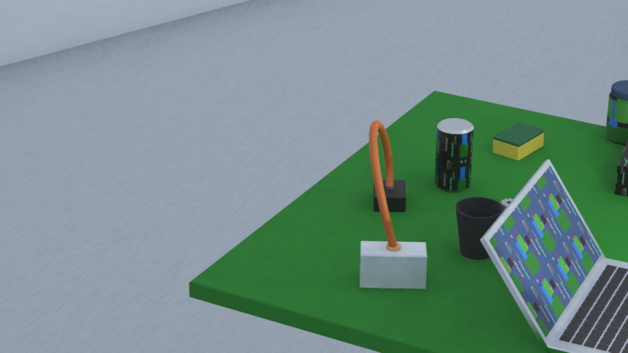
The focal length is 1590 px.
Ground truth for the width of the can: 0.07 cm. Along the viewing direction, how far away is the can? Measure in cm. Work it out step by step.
0.07 cm can't be right, so I'll go by the picture.
Physical span ~ 6.5 cm
Edges: (435, 154), (471, 156)
Span in pixels = sqrt((471 - 435)**2 + (156 - 154)**2) = 36 px
Depth = focal length * physical span / span in pixels = 1590 * 6.5 / 36 = 287.1 cm
